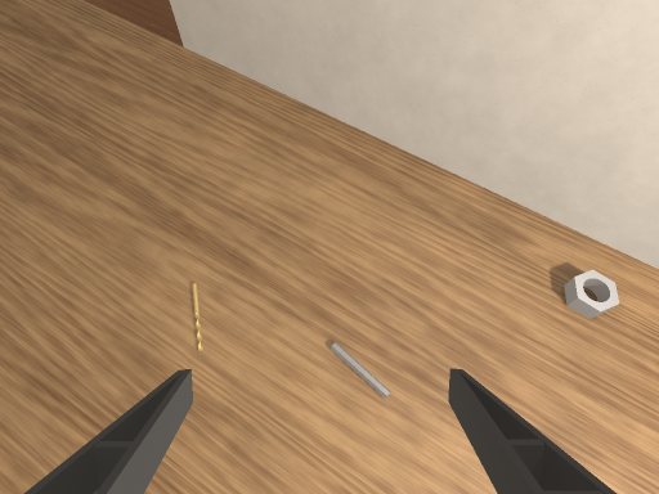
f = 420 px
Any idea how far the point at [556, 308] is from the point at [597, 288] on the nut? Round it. Roughly 0.05 m
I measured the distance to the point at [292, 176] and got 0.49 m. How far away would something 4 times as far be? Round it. 1.96 m
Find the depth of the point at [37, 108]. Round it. Roughly 0.54 m
